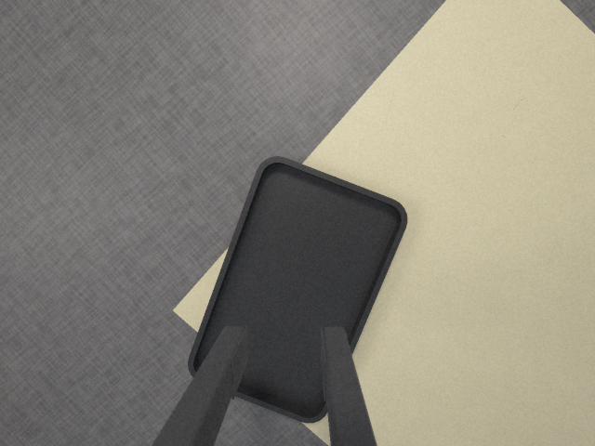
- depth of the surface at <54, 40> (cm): 20.3
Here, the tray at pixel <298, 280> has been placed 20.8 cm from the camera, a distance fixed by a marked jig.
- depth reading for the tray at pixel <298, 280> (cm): 20.8
